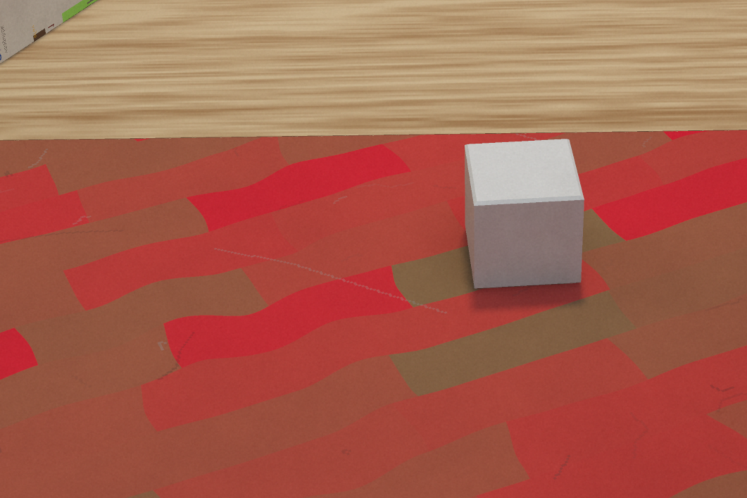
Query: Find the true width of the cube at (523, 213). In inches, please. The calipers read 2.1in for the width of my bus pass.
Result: Approximately 1.2in.
